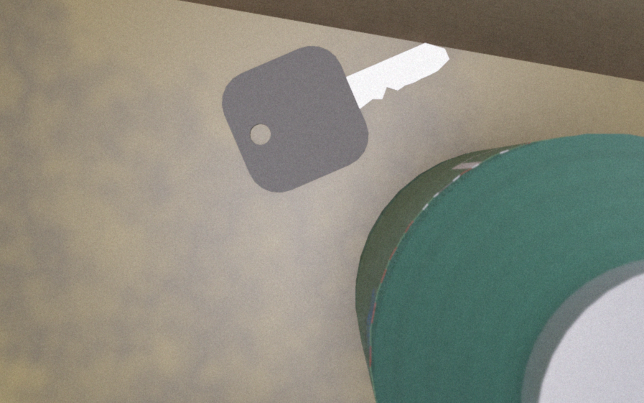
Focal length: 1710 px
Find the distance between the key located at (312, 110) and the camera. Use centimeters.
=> Maybe 32.8 cm.
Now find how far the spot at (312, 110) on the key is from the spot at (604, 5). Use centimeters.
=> That's roughly 10.9 cm.
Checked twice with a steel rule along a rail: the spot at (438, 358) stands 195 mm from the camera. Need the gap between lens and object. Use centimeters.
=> The stated value is 19.5 cm.
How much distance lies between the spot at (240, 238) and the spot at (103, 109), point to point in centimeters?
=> 3.6 cm
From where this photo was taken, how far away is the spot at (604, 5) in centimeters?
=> It's 22.6 cm away.
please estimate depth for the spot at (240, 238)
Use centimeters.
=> That's 33.1 cm.
